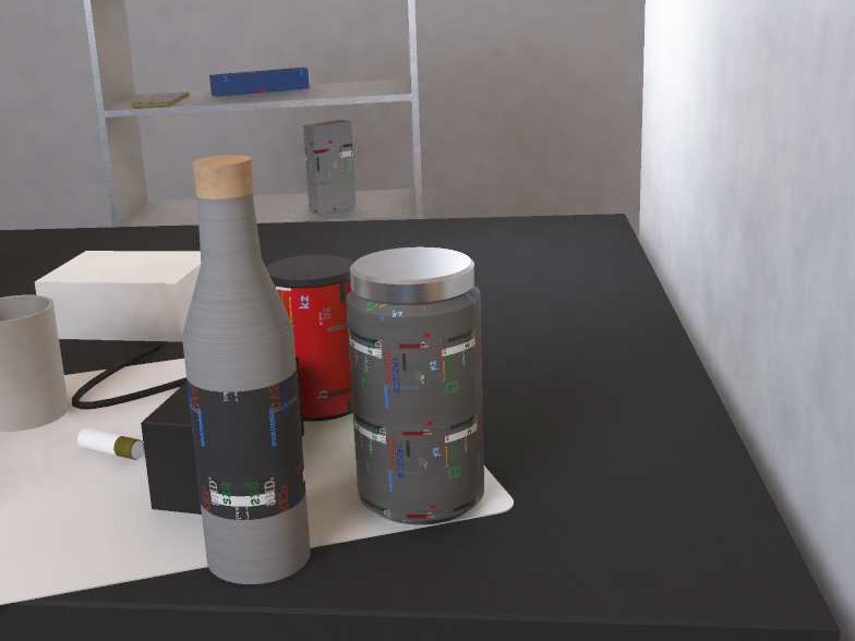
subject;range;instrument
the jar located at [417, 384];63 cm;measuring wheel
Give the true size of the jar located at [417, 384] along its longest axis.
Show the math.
Depth = 63.0 cm (your figure)
Endpoints: (412, 247), (418, 523)
Apparent size = sqrt((418 - 412)^2 + (523 - 247)^2) = 276 px
Focal length ≈ 1050 px
Physical size = depth * apparent size / focal length = 63.0 * 276 / 1050 = 16.6 cm
